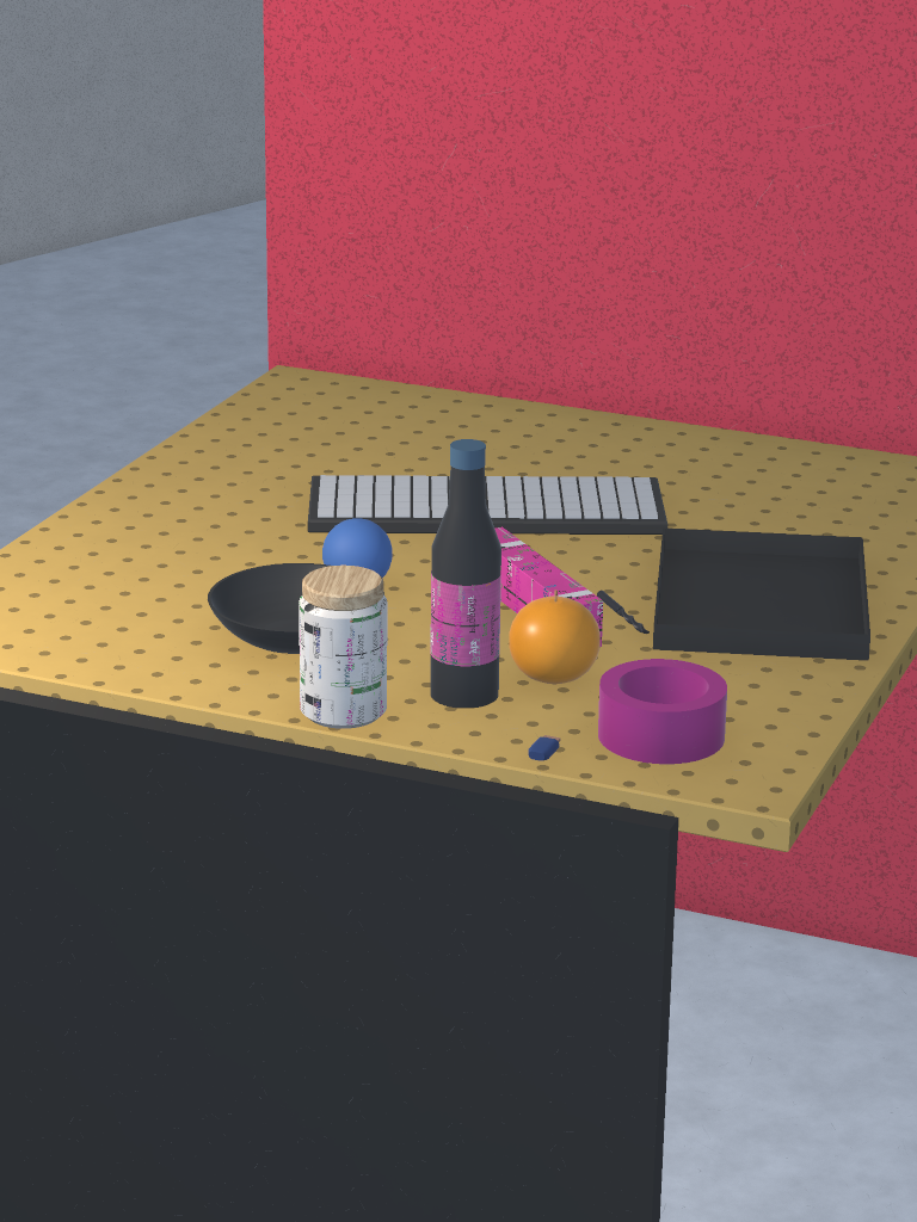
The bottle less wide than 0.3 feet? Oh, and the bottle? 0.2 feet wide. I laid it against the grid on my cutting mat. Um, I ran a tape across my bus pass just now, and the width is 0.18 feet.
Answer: yes
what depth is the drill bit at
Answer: 9.1 feet
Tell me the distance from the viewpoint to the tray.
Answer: 9.2 feet
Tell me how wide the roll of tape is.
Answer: 0.4 feet
